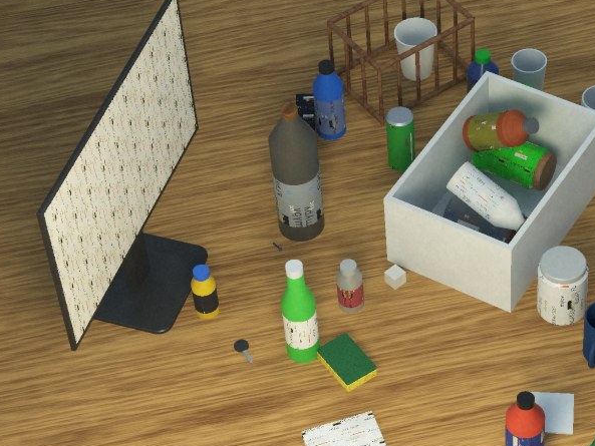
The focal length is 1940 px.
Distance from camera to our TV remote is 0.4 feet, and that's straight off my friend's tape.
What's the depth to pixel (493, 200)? about 11.5 feet
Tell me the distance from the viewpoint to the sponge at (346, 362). about 11.3 feet
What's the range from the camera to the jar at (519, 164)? about 12 feet
